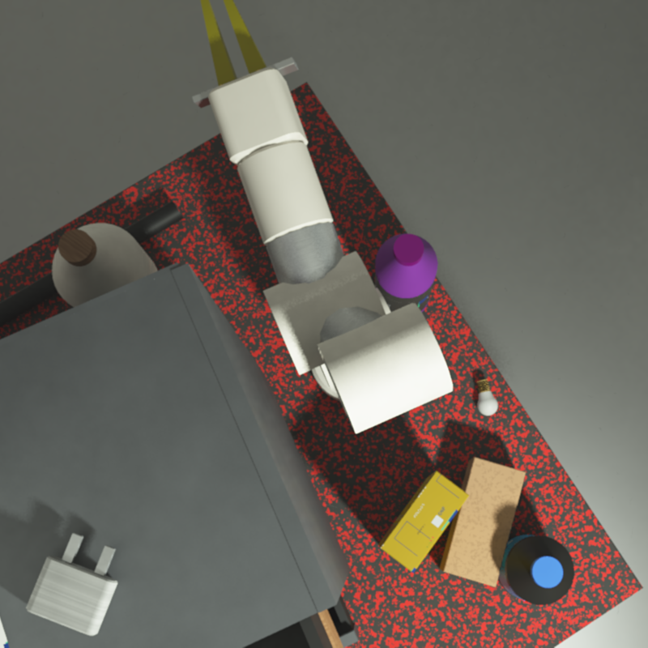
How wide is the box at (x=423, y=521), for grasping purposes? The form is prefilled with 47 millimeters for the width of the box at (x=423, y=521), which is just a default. 43 millimeters
